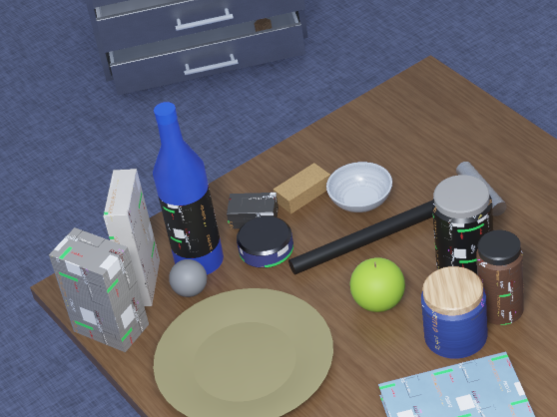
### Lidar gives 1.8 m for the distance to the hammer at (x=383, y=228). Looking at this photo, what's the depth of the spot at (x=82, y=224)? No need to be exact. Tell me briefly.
2.7 m from the camera.

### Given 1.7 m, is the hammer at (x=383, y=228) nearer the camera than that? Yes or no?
No.

